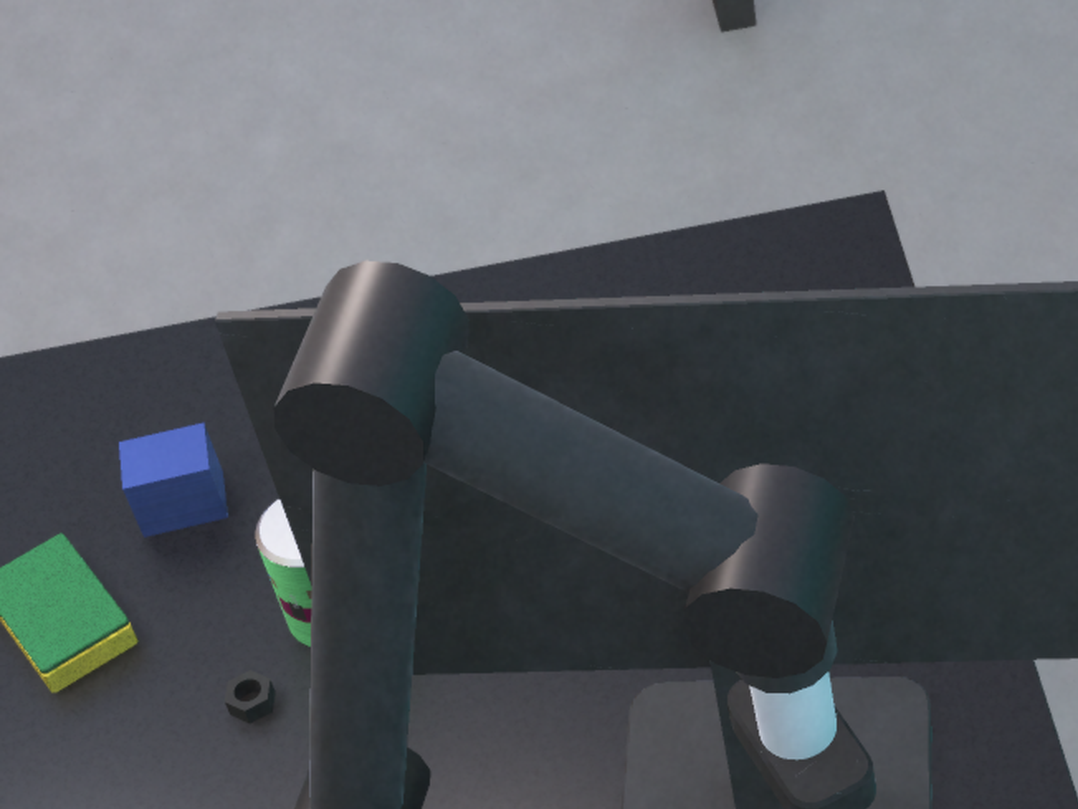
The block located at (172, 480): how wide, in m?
Maybe 0.07 metres.
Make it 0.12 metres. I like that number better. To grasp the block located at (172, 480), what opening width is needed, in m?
The block located at (172, 480): about 0.07 metres.
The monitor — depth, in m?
Depth: 1.49 metres.
